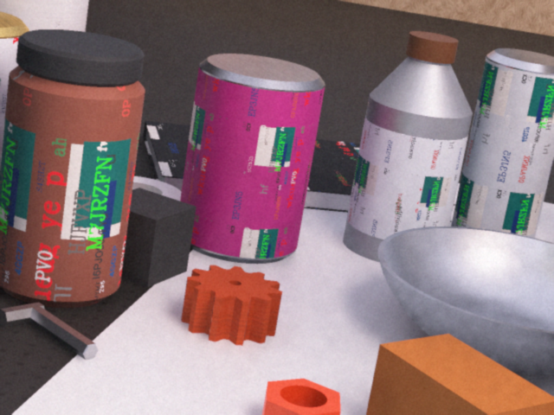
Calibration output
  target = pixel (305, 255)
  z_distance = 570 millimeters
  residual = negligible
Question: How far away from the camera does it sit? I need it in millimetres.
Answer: 570 millimeters

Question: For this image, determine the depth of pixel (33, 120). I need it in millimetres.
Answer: 450 millimeters

